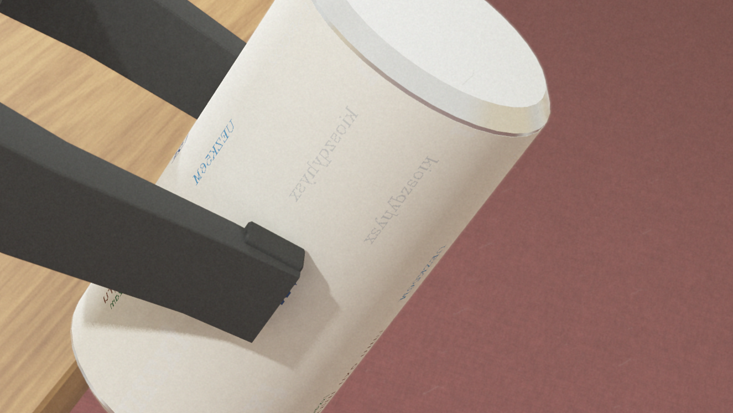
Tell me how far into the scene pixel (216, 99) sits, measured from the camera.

0.388 meters.

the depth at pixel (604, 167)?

2.981 meters.

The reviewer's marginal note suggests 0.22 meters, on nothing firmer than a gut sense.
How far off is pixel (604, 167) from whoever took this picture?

2.981 meters.

